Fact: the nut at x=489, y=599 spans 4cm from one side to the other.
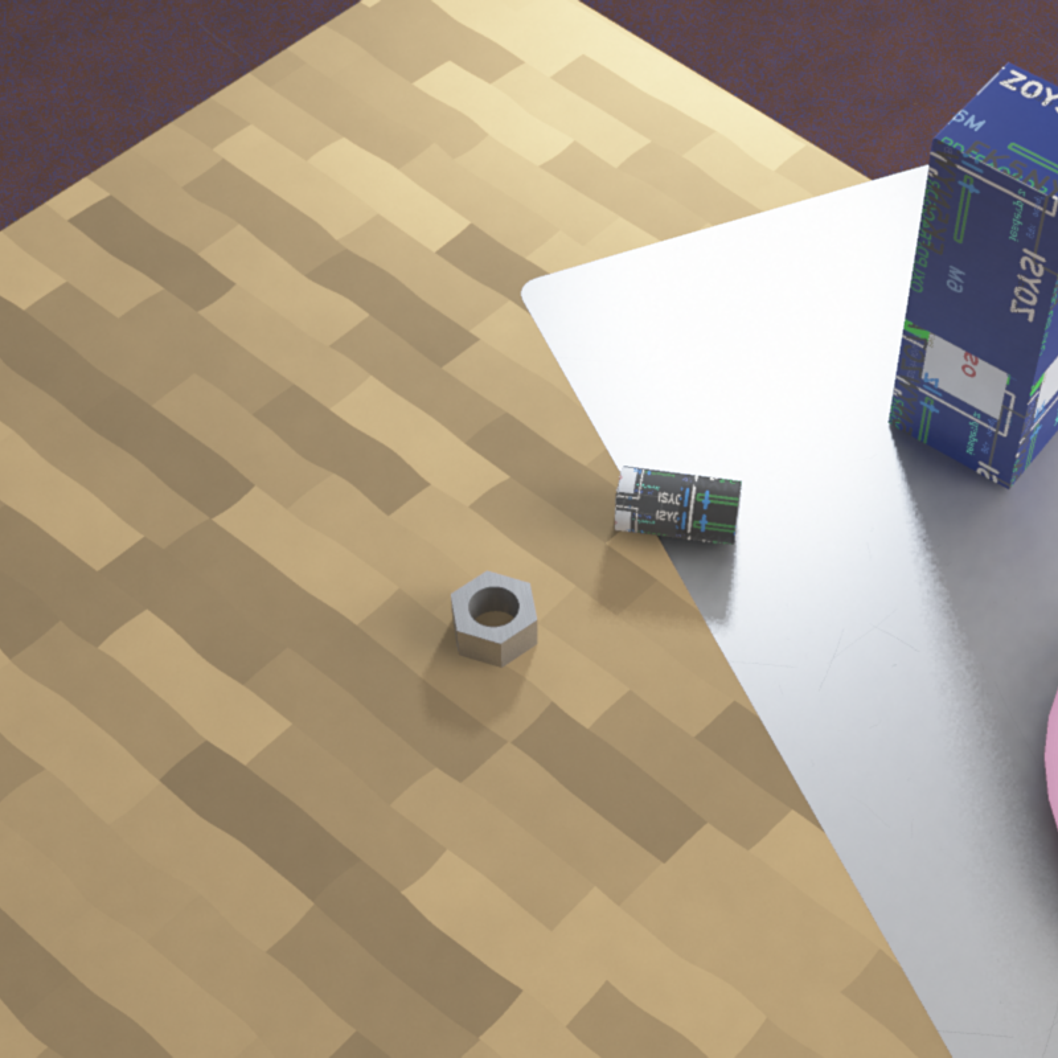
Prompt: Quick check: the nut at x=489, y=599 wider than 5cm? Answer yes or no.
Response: no

